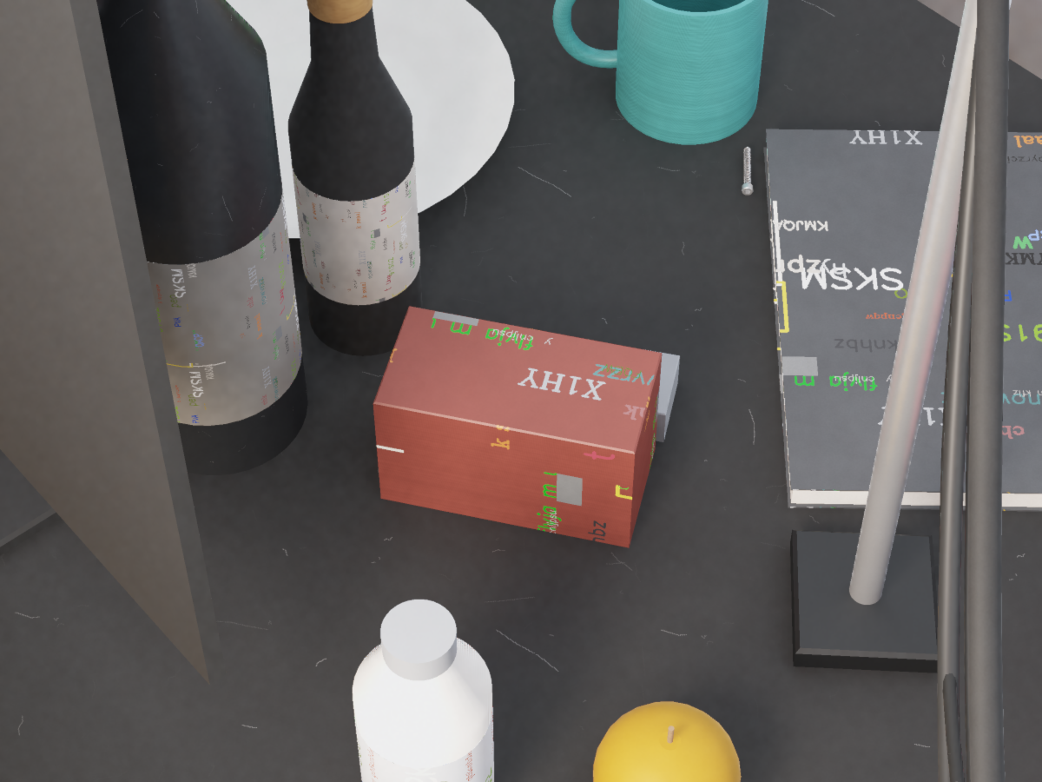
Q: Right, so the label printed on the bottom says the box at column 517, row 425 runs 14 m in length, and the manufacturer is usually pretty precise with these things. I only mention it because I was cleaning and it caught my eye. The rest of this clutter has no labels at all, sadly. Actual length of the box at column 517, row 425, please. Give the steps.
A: 14 m can't be right, so I'll go by the picture.
Depth ≈ 107.0 cm
Endpoints: (375, 397), (653, 452)
Size in the image = √((653 − 375)² + (452 − 397)²) = 283 px
Focal length ≈ 2250 px
Real size = depth × size in the image / focal length = 107.0 × 283 / 2250 = 13.5 cm
